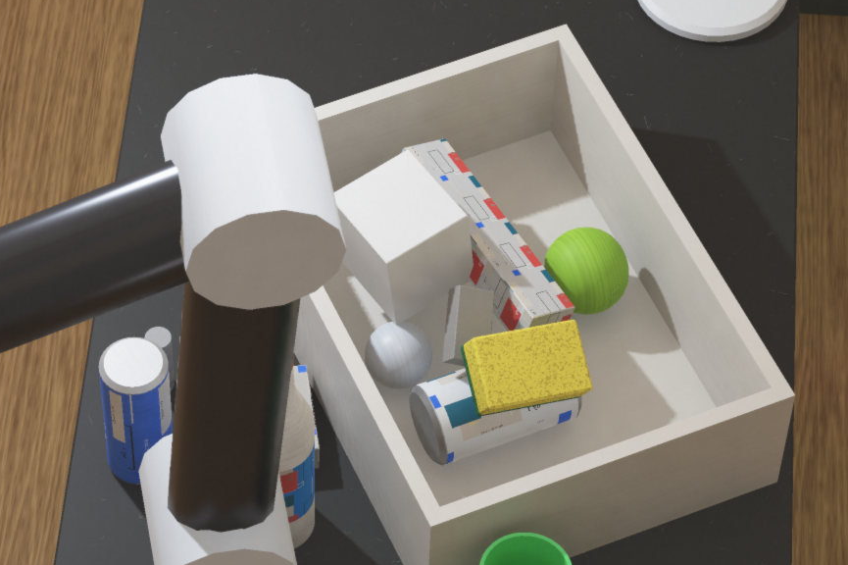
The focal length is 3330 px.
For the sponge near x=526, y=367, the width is 0.06 metres.
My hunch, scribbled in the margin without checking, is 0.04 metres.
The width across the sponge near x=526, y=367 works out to 0.06 metres.
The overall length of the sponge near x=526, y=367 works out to 0.09 metres.
